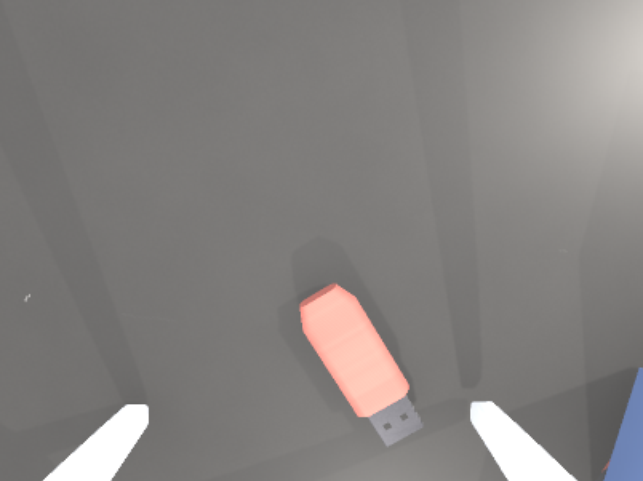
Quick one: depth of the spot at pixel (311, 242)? 12 cm
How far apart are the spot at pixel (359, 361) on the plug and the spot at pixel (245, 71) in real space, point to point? 8 cm
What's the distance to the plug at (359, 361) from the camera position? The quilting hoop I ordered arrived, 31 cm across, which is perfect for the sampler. 12 cm
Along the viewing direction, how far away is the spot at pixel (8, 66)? 11 cm
